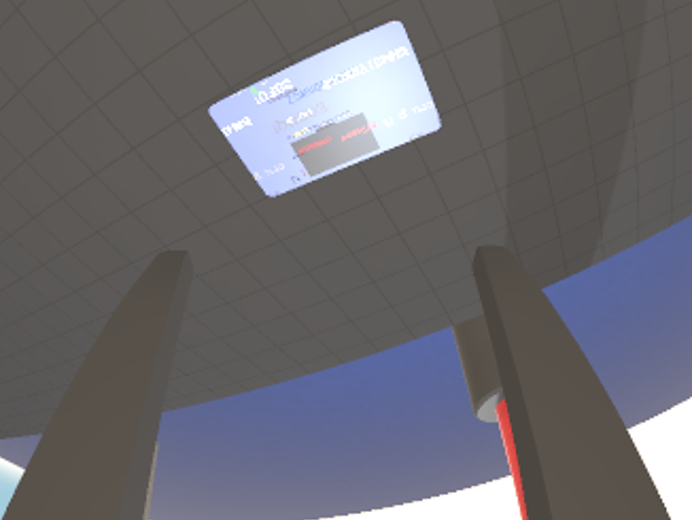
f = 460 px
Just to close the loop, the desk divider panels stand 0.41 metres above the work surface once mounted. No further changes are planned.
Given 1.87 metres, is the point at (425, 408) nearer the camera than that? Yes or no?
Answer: No
